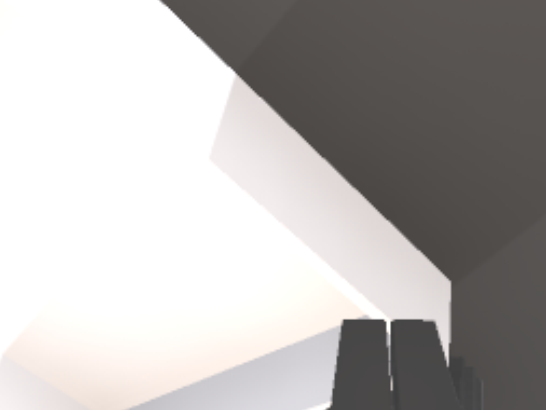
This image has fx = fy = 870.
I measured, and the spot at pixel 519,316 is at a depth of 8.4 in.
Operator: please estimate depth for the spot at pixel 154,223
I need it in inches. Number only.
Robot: 8.1
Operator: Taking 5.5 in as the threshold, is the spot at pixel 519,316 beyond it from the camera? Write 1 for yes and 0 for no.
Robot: 1
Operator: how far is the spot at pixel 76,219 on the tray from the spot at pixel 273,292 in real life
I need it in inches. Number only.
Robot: 2
